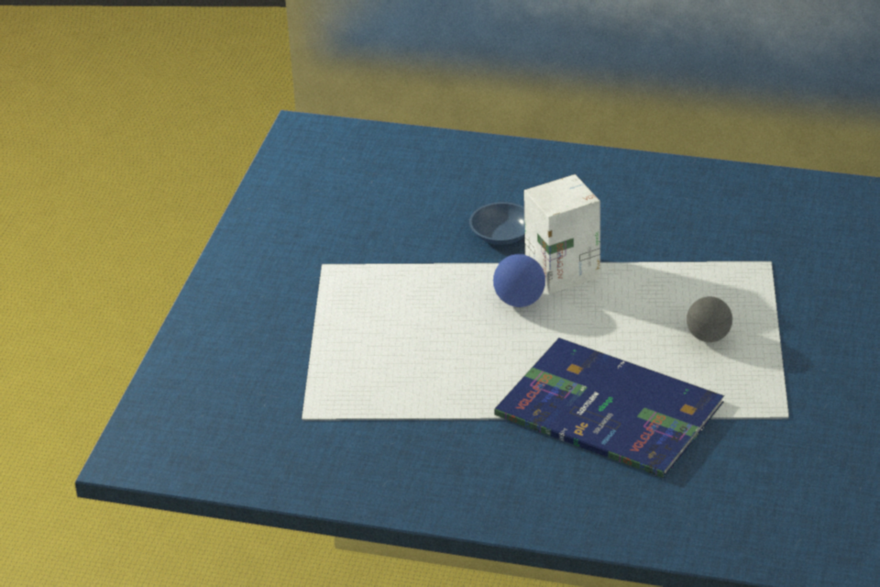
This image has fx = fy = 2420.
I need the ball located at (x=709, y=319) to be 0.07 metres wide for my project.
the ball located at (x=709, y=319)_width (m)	0.05
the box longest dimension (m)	0.14
